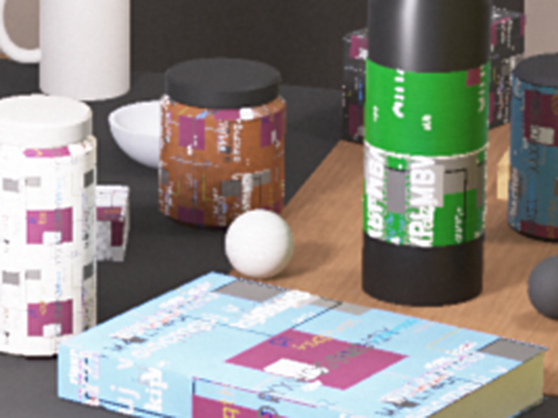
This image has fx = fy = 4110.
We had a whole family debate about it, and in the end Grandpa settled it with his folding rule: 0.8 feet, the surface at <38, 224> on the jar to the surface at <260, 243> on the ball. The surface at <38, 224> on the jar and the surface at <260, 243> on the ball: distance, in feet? 0.8 feet
